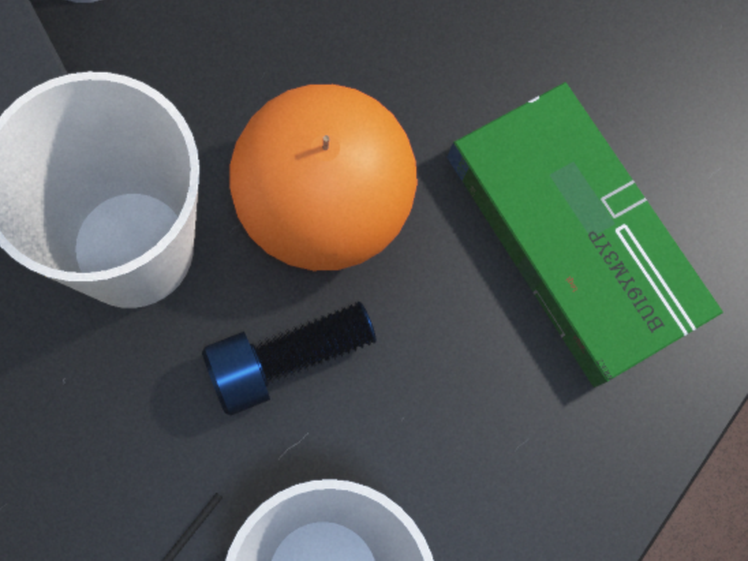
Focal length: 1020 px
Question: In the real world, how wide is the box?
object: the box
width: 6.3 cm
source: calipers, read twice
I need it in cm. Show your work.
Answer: Physical size ≈ 6.3 cm (from the question)
There's nothing to calculate: the width is 6.3 cm.
